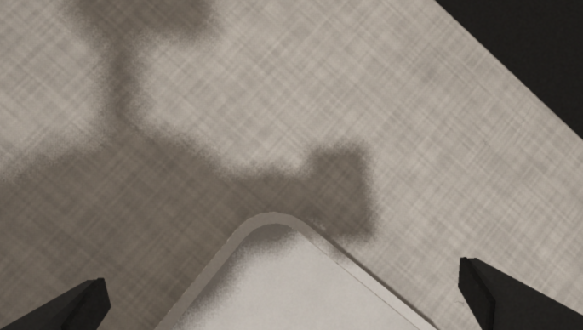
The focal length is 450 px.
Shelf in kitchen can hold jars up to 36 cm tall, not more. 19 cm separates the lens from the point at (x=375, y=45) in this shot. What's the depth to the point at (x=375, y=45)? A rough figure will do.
19 cm

